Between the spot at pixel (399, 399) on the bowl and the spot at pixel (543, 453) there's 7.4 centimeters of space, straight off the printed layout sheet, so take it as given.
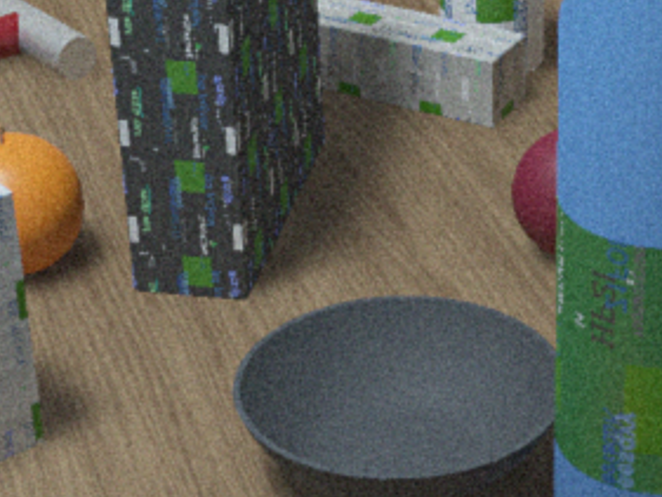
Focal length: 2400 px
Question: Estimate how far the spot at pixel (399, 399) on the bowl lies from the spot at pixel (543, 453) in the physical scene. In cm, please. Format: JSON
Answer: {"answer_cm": 7.4}

